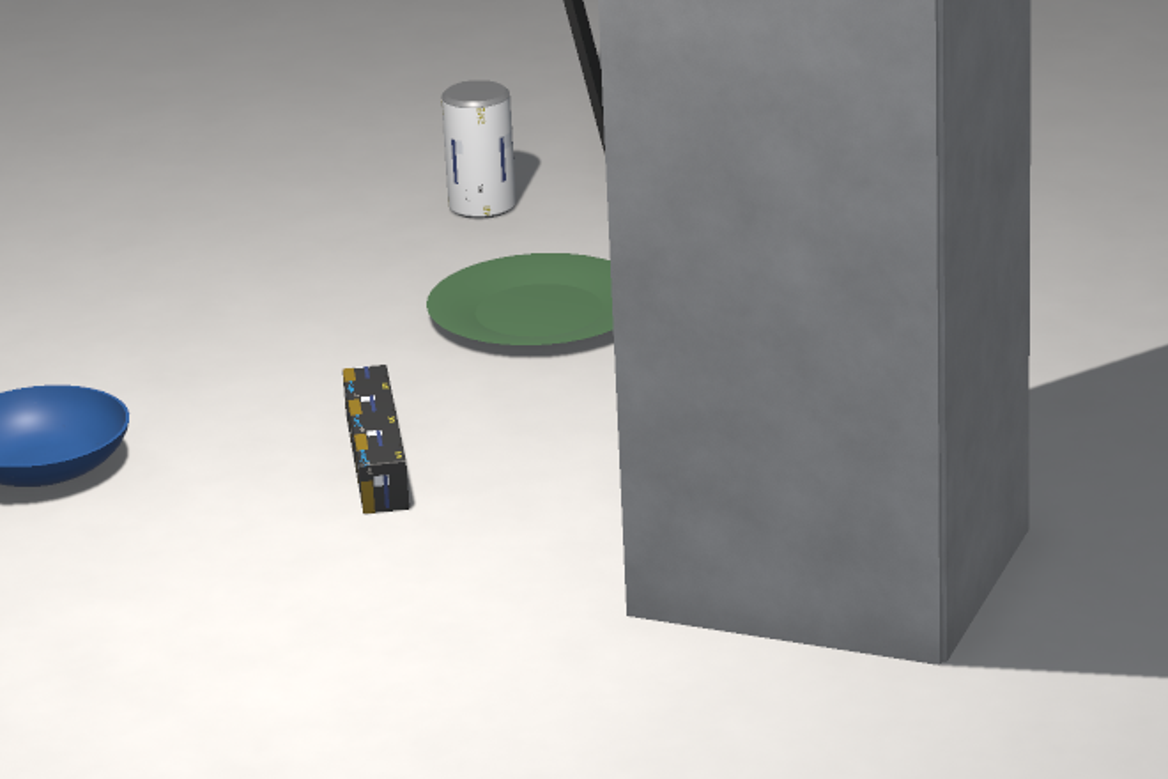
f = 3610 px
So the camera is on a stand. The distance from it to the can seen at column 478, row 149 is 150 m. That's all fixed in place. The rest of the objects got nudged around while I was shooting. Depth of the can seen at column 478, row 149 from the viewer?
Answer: That 150 m doesn't fit this picture. I'd estimate 3.48 m.
